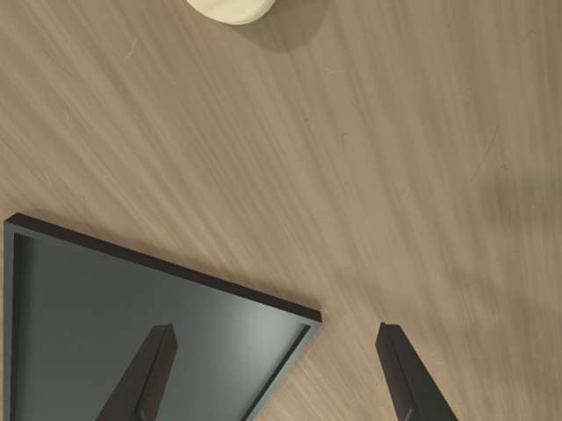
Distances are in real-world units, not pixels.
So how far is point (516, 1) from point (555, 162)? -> My estimate is 85 millimetres.
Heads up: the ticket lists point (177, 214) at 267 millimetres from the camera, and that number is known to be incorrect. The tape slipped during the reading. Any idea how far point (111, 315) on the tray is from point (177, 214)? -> 99 millimetres or so.
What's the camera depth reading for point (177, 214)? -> Close to 181 millimetres.
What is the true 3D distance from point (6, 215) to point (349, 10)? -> Looks like 216 millimetres.
